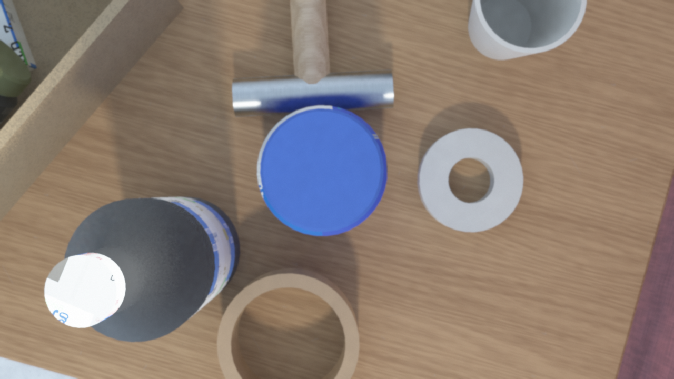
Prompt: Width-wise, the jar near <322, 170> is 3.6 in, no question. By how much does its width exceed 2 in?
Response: 1.6 in

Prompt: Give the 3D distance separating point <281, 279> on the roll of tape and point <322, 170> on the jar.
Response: 4.1 in

